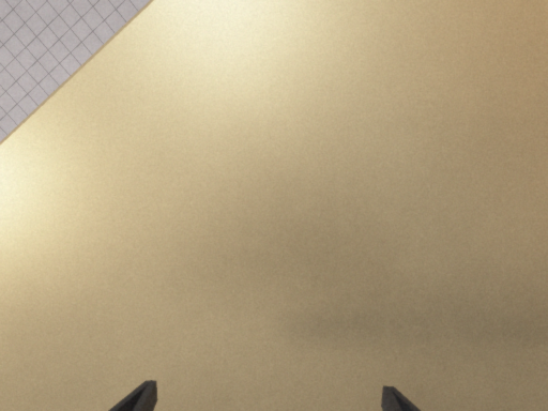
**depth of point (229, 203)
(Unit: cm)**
14.8

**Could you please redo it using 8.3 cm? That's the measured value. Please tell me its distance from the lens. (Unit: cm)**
8.3

